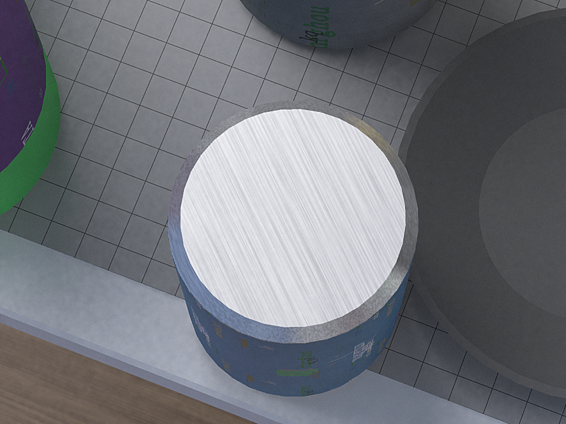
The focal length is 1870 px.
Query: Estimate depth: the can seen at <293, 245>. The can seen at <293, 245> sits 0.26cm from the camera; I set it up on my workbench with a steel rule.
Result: 0.26cm can't be right. It looks like about 54cm.
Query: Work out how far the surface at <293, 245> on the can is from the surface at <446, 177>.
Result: 12cm.
